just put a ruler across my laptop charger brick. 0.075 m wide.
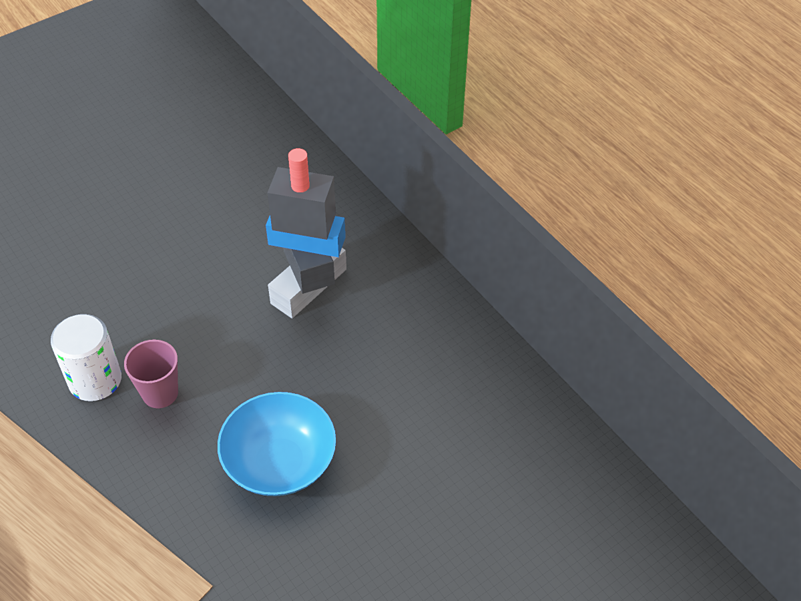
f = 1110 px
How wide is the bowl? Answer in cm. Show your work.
Depth ≈ 145.8 cm
Edge pixels: (217, 444), (335, 444)
Apparent span = 335 - 217 = 118 px
True span = depth · apparent span / focal length = 145.8 · 118 / 1110 = 15.5 cm
